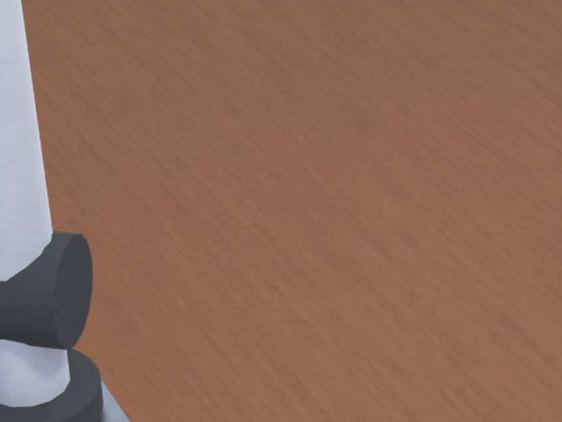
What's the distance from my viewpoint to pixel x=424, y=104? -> 3.49 m
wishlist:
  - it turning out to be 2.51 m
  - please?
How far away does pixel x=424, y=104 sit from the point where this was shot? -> 3.49 m
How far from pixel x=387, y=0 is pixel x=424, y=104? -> 0.5 m
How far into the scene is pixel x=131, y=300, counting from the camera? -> 2.93 m
